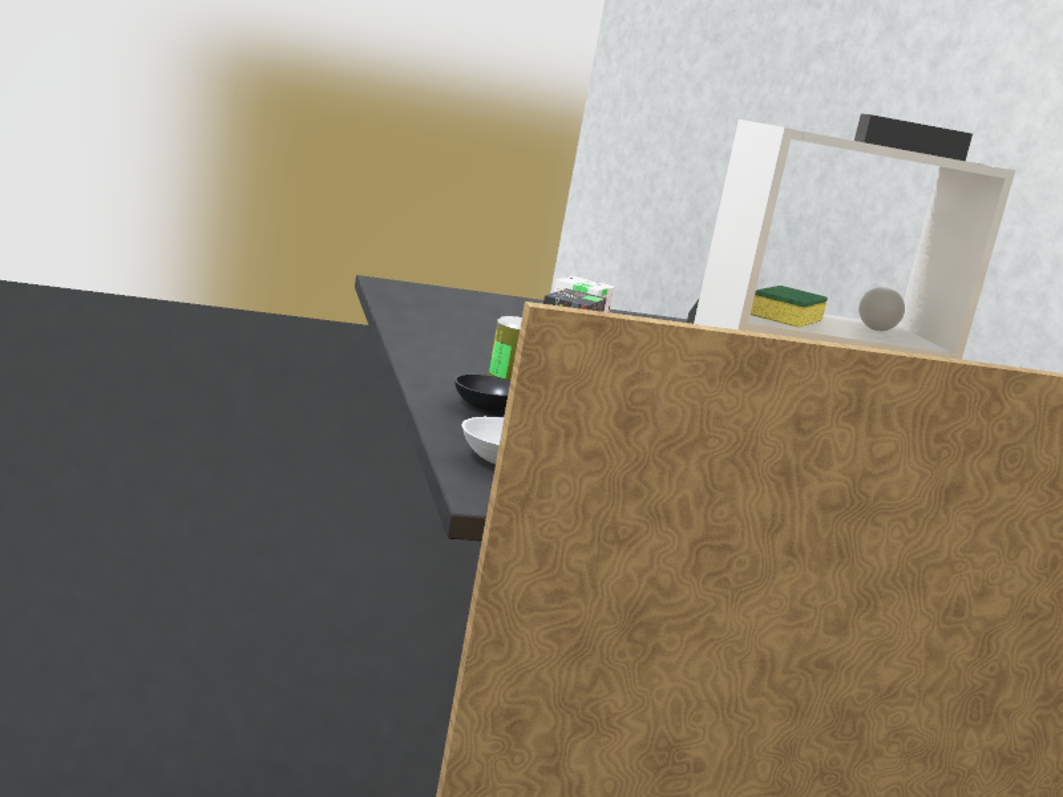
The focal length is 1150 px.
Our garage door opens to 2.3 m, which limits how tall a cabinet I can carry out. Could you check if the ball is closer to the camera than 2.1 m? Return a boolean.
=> True
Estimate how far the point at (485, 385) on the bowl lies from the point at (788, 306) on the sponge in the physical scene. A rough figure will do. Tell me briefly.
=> Close to 0.5 m.
